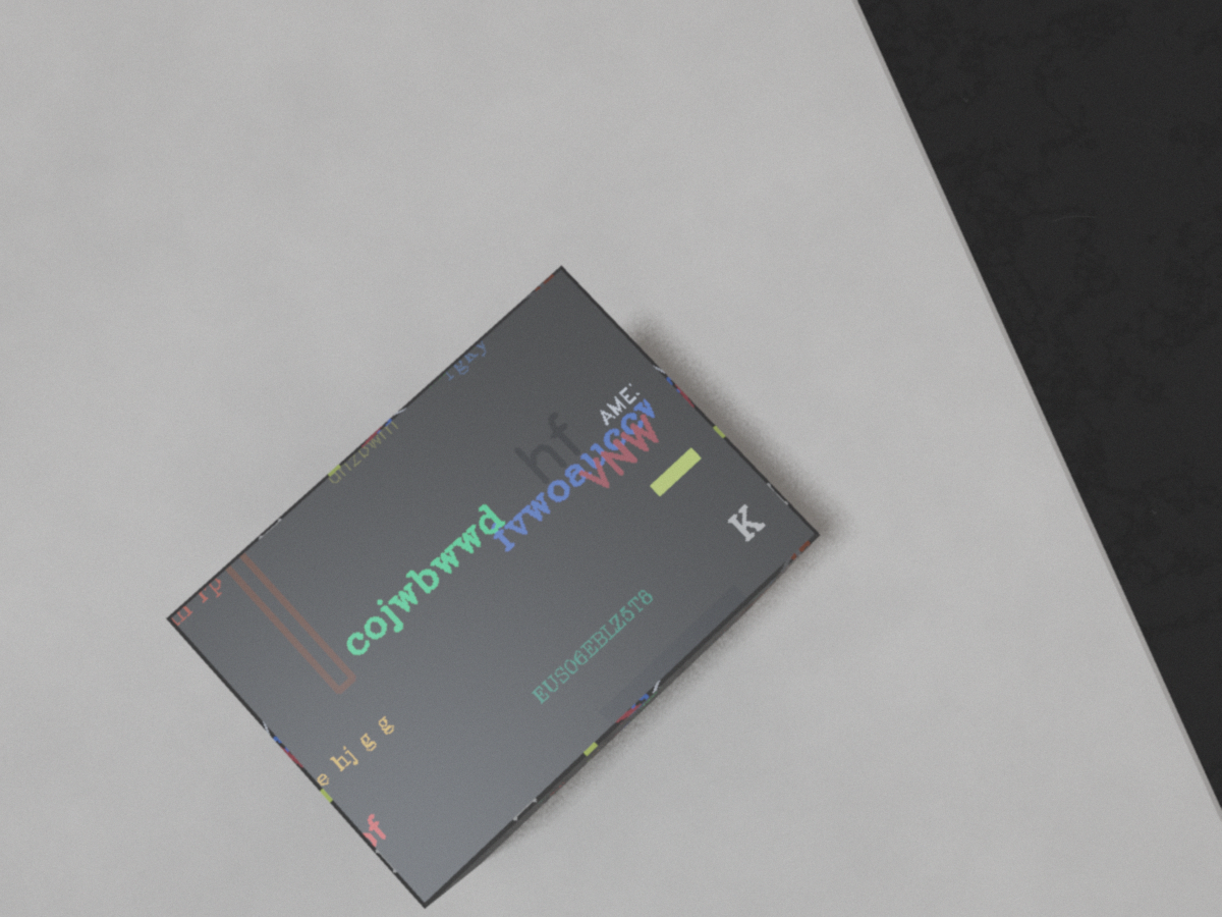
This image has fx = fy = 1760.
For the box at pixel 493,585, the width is 92 millimeters.
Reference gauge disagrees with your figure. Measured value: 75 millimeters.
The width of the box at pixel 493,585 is 75 millimeters.
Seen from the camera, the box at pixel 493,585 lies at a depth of 246 millimeters.
